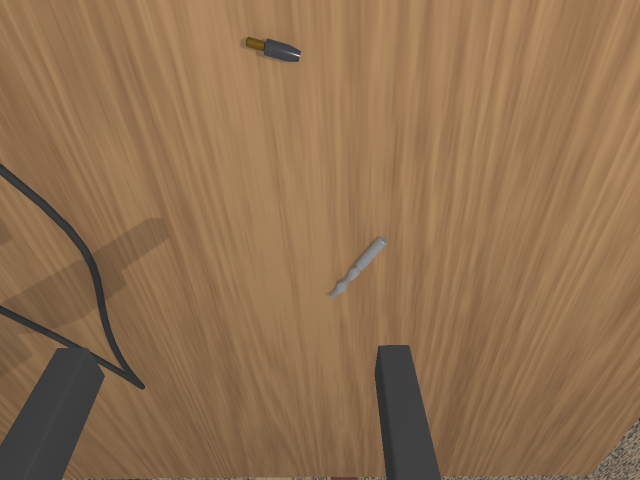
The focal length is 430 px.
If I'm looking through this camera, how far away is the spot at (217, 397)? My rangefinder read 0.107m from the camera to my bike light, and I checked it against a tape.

It's 0.499m away.

